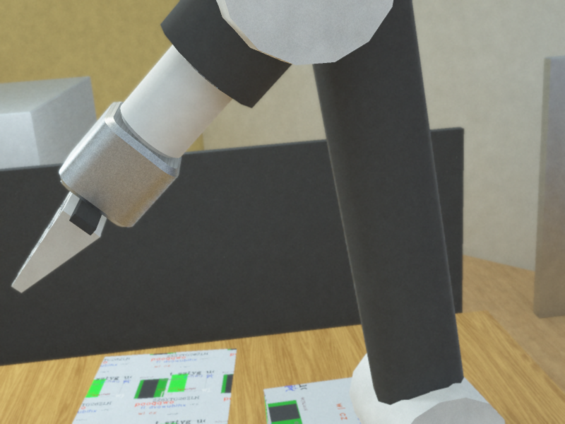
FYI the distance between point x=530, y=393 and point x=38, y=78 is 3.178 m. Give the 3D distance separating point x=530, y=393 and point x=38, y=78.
3.178 m

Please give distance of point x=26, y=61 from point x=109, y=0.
~0.581 m

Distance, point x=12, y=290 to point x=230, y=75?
~0.788 m

